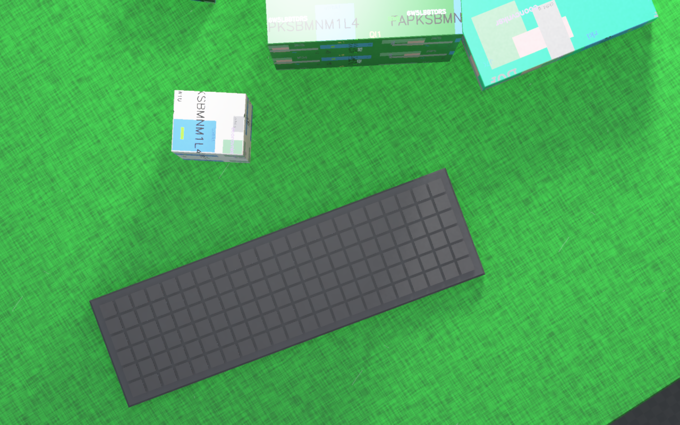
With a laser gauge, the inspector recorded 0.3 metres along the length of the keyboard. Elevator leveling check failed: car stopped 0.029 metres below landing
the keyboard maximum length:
0.3 metres
